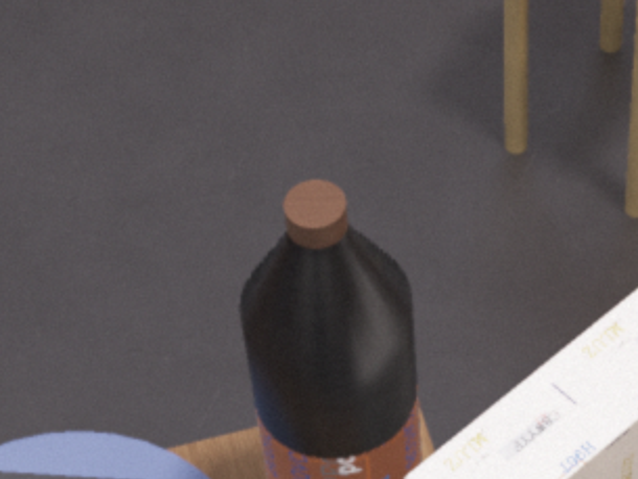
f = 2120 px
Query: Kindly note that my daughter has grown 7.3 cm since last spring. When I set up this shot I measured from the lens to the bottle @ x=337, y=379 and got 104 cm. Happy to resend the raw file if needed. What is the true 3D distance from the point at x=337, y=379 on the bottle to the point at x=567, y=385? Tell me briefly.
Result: Straight line: 11.9 cm.
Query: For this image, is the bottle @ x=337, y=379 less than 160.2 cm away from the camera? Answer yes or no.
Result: Yes.
